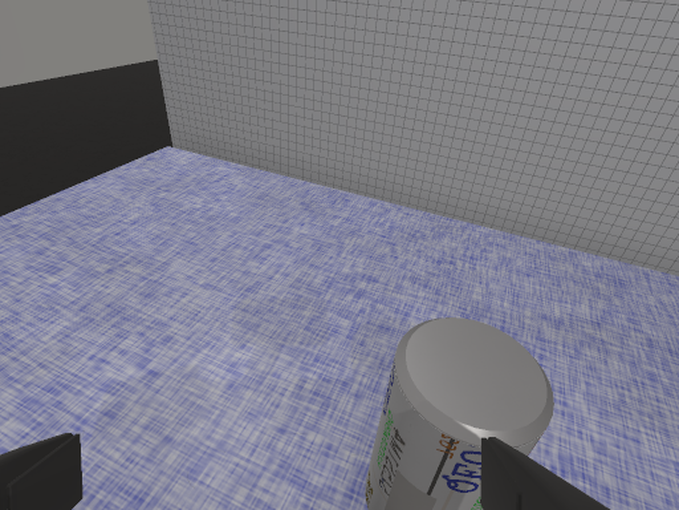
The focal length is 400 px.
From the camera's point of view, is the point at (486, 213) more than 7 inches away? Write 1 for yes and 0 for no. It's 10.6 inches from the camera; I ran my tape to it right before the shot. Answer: 1
